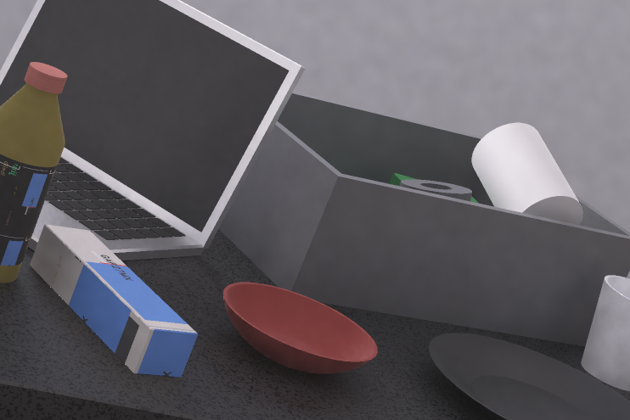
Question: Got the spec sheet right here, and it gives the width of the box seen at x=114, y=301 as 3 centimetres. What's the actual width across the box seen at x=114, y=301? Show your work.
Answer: Real size: about 3.0 cm (your figure)
So the width is 3.0 cm.
